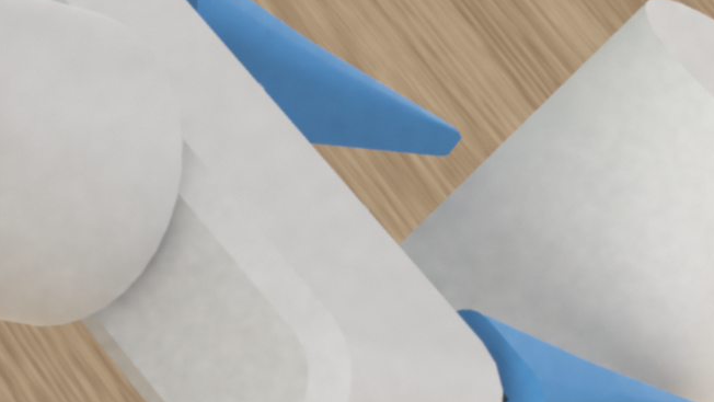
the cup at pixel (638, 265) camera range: 853 millimetres.
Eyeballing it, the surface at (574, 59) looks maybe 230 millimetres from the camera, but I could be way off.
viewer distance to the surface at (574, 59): 2545 millimetres.
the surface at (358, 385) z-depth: 719 millimetres.
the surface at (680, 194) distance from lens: 850 millimetres.
